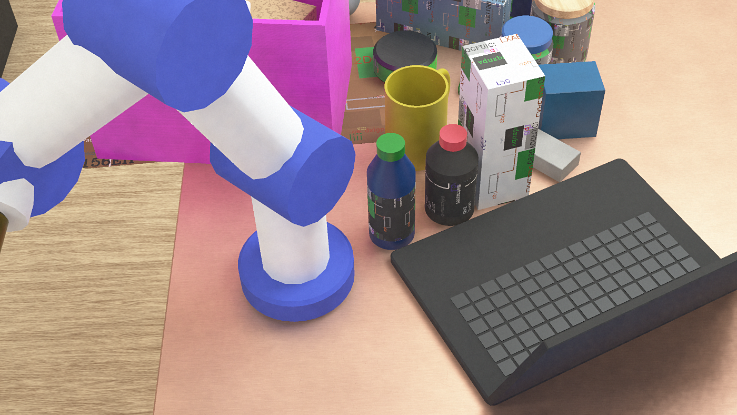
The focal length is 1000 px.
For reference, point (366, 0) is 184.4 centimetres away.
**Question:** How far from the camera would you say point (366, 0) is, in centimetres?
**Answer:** 184.4 centimetres

